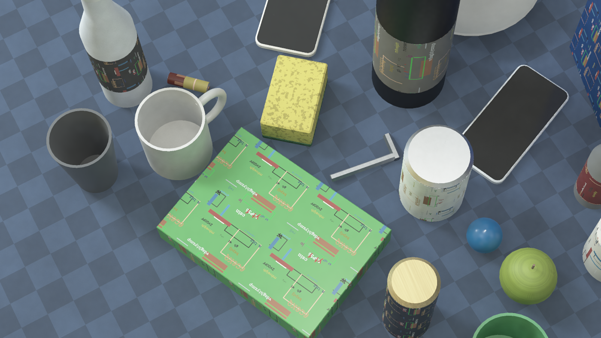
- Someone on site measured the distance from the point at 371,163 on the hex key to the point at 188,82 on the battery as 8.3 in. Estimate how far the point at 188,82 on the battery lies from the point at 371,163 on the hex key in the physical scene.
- It comes to 8.3 in.
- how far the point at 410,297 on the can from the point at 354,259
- I get 4.6 in.
